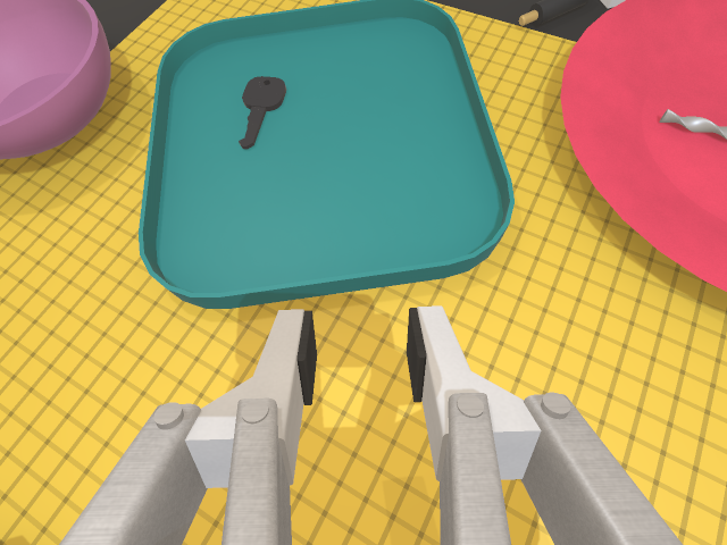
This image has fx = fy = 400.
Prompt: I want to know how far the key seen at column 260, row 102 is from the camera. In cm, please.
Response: 22.2 cm from the camera.

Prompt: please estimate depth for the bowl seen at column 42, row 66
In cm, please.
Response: It's about 24.3 cm away.

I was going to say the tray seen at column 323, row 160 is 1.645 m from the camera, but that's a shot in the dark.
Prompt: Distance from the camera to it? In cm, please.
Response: Maybe 20.7 cm.

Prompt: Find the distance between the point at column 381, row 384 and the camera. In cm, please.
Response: I'd say 16.3 cm.

